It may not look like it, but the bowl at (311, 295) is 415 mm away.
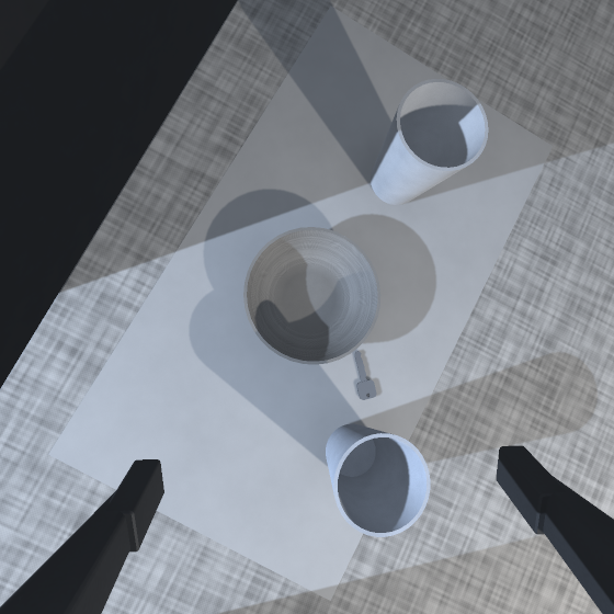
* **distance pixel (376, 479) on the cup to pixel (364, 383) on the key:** 92 mm.
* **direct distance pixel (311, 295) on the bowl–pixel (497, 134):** 290 mm.
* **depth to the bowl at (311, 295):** 415 mm.
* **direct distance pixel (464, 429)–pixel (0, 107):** 755 mm.
